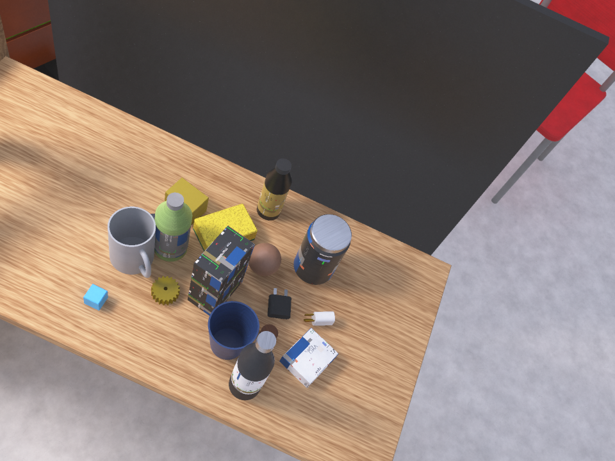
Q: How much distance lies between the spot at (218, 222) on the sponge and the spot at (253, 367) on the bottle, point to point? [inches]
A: approximately 14.3 inches
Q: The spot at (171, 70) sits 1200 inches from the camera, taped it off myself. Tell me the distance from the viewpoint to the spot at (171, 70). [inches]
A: About 61.7 inches, going by the photo. Is 1200 inches a typo?
